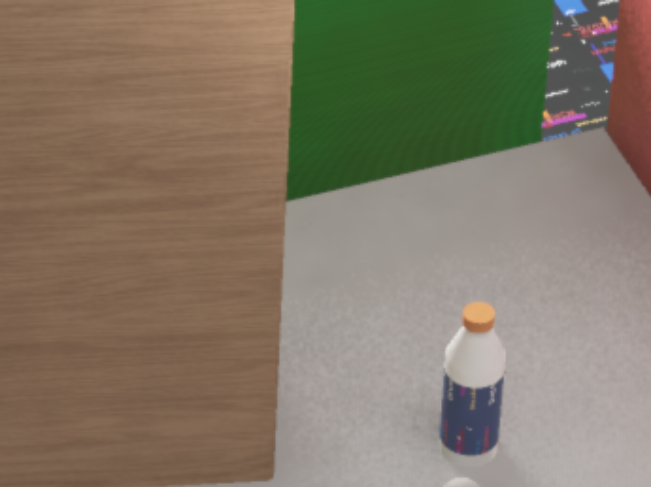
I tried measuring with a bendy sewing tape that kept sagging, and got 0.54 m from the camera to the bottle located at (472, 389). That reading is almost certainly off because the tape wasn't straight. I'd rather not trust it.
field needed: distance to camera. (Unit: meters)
4.72 m
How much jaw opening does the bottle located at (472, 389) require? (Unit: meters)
0.06 m
